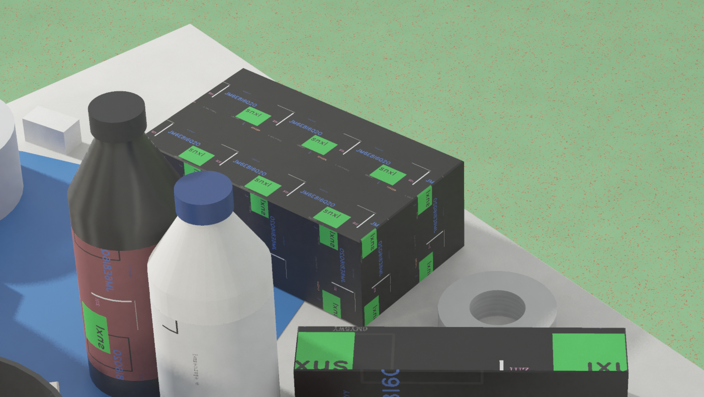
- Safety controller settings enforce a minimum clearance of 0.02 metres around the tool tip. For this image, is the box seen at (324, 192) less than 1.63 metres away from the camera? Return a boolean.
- true
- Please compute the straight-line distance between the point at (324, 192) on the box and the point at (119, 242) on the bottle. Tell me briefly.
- Roughly 0.16 metres.
